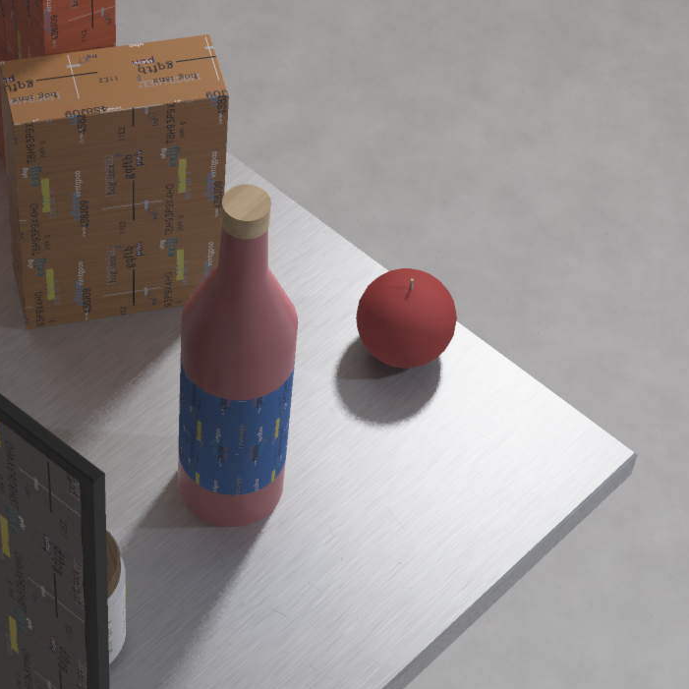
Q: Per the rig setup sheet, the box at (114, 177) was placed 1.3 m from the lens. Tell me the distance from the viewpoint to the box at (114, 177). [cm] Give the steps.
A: Depth = 130.0 cm, as given
No estimate is needed, so the answer is 130.0 cm.
